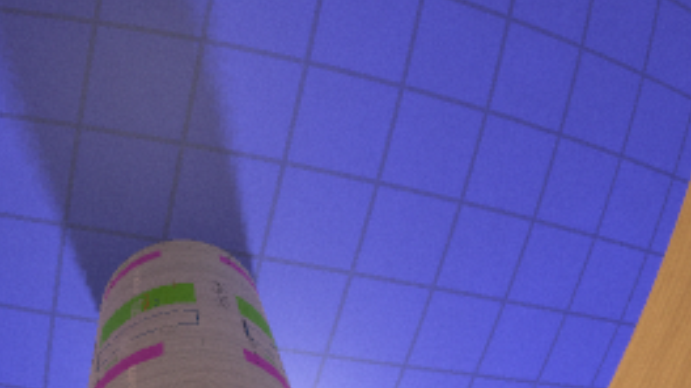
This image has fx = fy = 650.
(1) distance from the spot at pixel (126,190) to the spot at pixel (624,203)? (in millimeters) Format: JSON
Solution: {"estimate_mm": 234}
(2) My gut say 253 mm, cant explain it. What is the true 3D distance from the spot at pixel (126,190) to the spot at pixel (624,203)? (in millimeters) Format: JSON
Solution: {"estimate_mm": 234}
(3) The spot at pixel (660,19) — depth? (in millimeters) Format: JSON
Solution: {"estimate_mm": 286}
